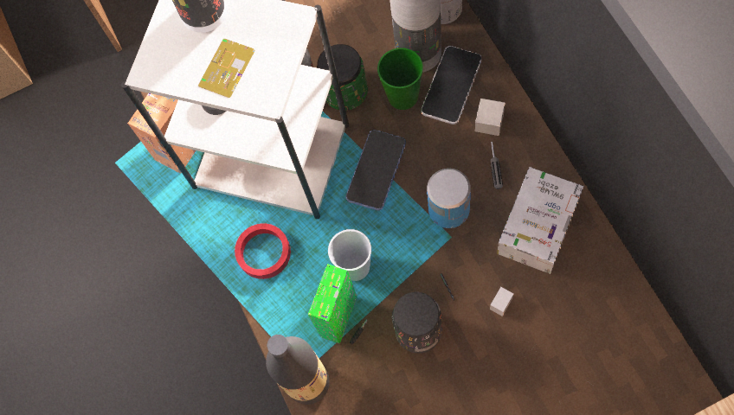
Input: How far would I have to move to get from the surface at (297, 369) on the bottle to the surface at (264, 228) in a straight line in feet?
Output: approx. 1.2 ft
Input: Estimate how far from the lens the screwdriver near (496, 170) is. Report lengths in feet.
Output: approx. 5.7 ft
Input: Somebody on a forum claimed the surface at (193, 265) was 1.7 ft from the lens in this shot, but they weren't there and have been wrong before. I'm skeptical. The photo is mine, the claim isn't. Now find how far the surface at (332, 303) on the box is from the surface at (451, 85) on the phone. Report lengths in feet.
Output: approx. 1.7 ft
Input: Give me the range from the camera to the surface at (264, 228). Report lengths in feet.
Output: approx. 5.7 ft
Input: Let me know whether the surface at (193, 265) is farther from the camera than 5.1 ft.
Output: yes
